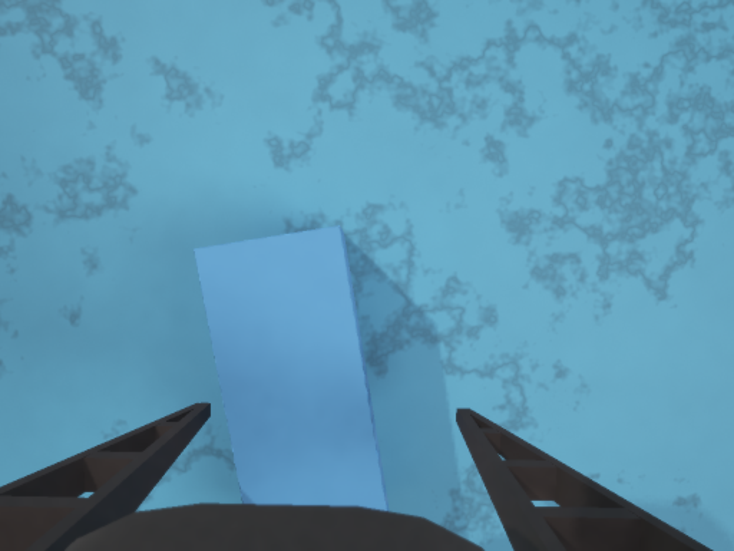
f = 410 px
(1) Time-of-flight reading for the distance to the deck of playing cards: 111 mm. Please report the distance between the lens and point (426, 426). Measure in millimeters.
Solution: 190 mm.
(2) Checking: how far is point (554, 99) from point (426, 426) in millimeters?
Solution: 157 mm.
